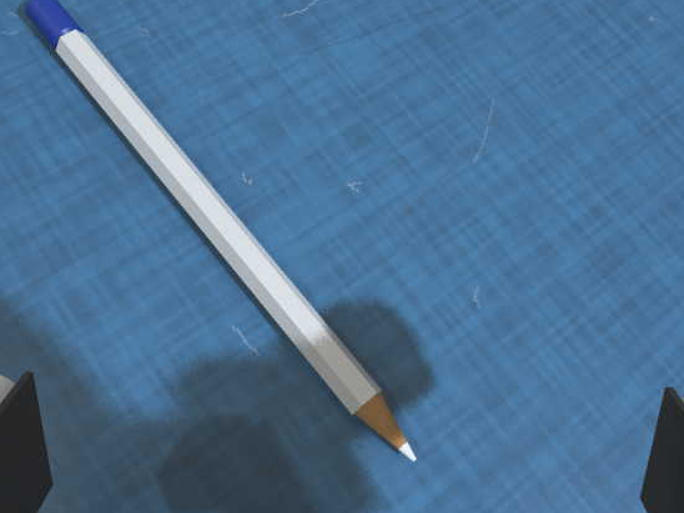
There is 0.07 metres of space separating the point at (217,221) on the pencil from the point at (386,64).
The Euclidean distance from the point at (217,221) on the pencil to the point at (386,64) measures 0.07 metres.
